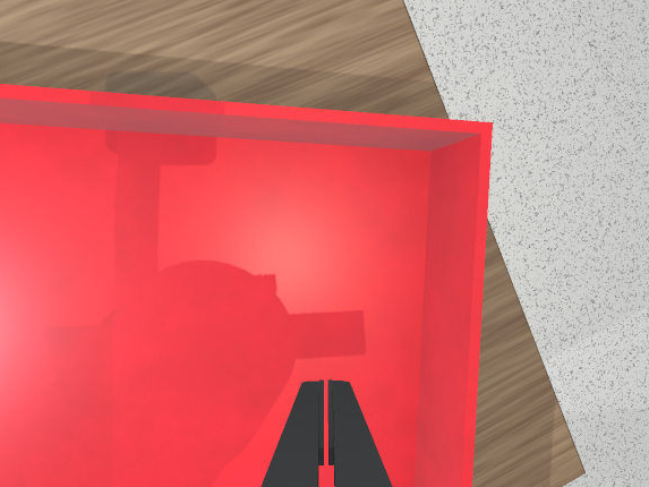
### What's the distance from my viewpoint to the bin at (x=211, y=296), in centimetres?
24.5 cm

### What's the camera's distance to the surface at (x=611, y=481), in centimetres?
142.5 cm

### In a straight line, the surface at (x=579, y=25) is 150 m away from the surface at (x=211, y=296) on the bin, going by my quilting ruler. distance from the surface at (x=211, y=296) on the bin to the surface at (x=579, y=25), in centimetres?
About 149.2 cm, going by the photo. Is 150 m a typo?

